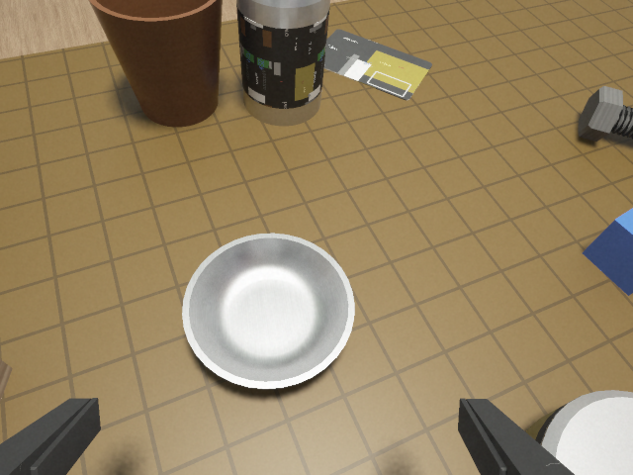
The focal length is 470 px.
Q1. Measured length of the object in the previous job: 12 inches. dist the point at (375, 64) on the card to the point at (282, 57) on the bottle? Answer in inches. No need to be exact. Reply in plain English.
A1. approx 5 inches

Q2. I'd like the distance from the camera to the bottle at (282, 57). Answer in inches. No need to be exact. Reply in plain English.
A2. 11 inches, roughly.

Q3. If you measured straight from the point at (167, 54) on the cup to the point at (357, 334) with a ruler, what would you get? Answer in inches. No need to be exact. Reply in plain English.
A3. approx 7 inches

